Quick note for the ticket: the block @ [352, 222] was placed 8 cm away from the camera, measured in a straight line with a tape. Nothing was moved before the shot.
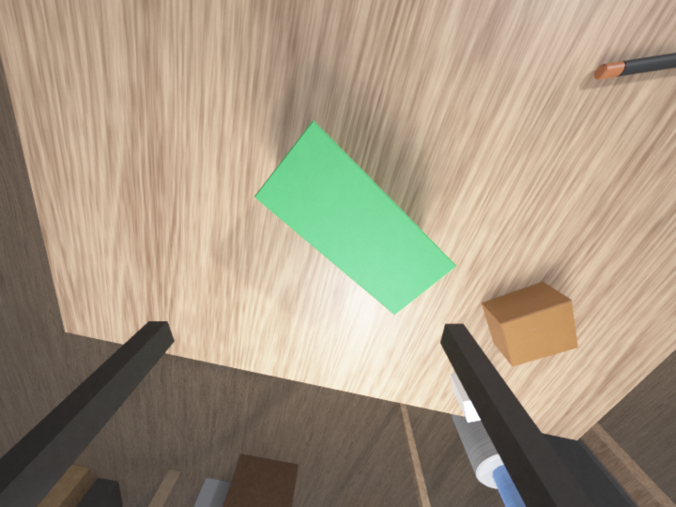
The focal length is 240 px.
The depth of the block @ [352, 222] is 8 cm.
